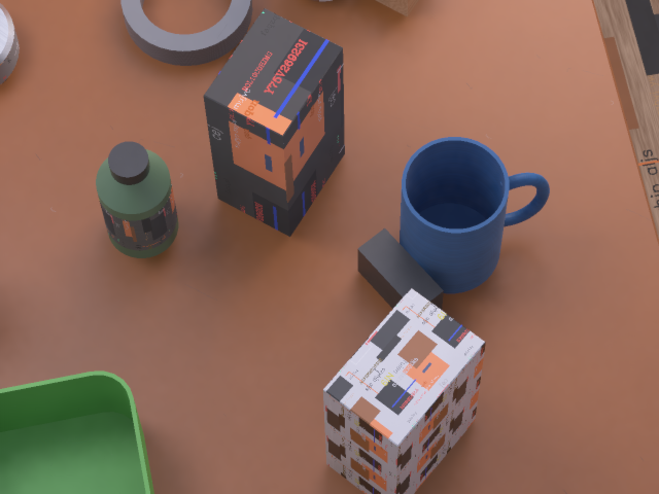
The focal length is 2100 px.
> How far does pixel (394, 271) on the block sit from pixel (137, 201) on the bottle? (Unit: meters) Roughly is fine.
Approximately 0.2 meters.
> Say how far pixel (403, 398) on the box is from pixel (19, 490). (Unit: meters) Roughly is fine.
Approximately 0.3 meters.
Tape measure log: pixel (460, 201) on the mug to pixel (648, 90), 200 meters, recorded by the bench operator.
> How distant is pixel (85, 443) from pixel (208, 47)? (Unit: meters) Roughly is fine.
Approximately 0.3 meters.
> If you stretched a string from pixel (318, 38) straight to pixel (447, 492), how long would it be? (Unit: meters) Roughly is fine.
Approximately 0.3 meters.
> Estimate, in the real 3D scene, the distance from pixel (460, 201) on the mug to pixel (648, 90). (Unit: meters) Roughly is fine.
I think there's been a mix-up: it looks like 1.2 meters, not 200 meters.
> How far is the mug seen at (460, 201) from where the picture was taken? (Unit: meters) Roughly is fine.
Approximately 1.7 meters.
